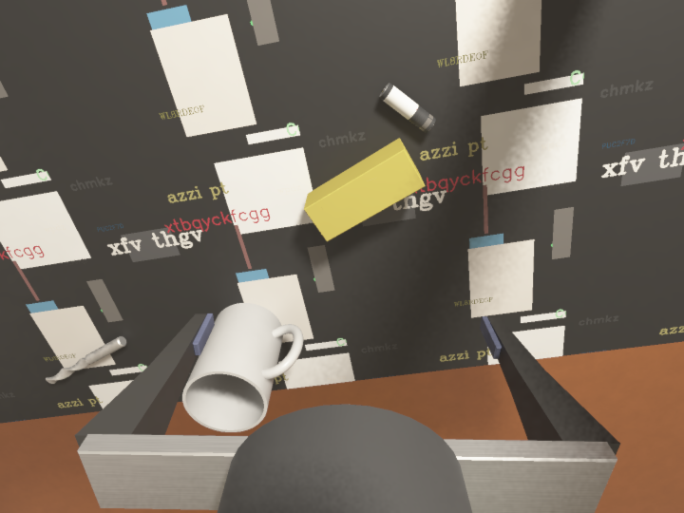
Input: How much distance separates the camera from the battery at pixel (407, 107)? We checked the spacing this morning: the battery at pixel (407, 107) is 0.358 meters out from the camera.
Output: 0.358 meters
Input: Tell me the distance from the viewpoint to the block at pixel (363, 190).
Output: about 0.365 meters
